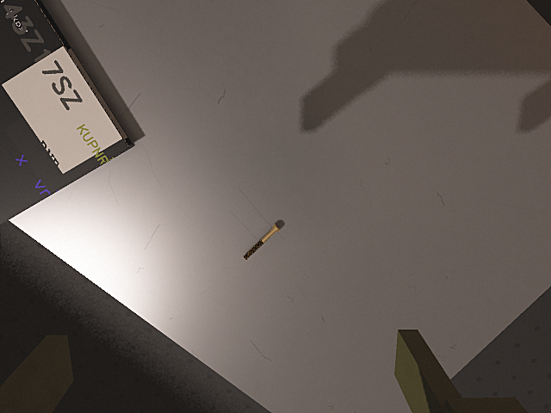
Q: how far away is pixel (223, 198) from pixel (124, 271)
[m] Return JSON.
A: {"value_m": 0.071}
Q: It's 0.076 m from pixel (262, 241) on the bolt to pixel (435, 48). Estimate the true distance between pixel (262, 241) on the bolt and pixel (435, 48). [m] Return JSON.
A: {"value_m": 0.076}
